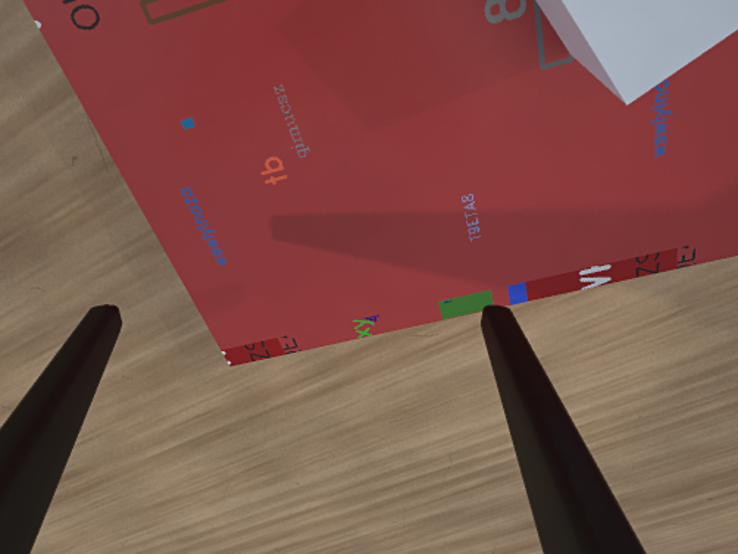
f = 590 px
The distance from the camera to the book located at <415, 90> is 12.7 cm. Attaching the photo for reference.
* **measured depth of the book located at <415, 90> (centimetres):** 12.7
